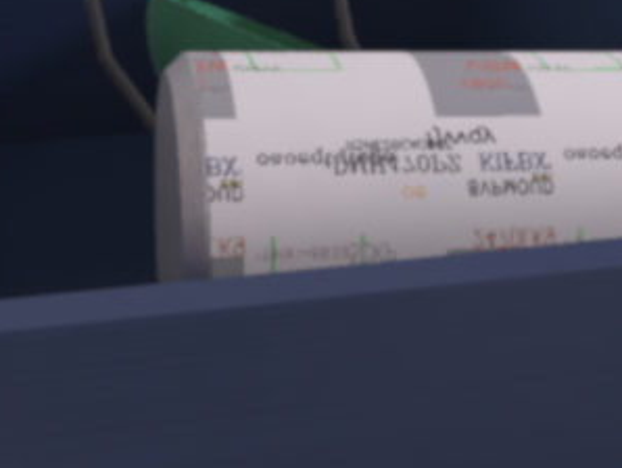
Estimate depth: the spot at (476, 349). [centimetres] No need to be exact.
~28 centimetres.

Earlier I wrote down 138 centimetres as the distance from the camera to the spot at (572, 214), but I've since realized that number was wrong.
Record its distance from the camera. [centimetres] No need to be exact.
~31 centimetres.

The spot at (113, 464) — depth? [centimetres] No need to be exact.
~28 centimetres.

